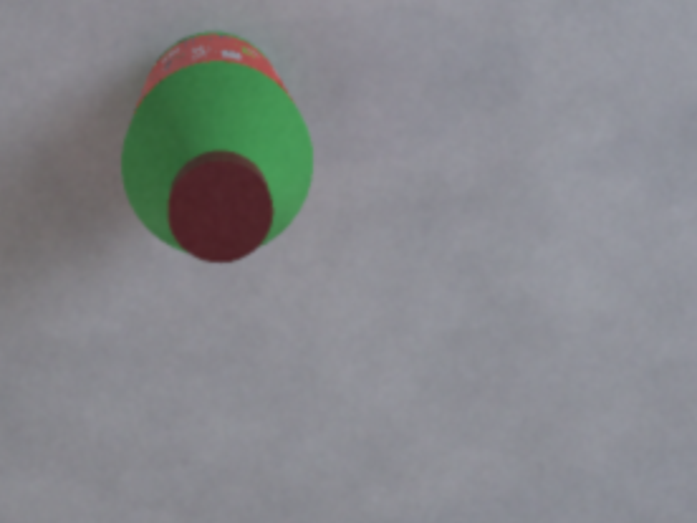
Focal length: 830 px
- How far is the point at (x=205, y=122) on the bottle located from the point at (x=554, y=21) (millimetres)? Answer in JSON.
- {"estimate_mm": 213}
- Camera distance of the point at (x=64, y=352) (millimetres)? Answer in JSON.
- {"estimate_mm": 424}
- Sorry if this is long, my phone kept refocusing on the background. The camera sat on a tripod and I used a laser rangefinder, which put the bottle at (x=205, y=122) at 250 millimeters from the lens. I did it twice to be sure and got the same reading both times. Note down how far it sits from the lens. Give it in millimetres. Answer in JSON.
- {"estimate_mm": 250}
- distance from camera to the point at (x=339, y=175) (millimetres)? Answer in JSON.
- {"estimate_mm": 411}
